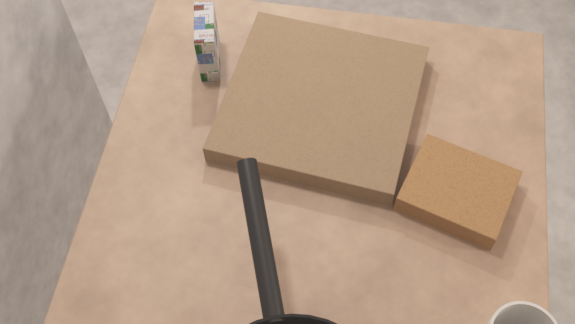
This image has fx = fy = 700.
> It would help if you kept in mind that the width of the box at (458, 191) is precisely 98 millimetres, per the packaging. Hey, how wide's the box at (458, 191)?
98 millimetres
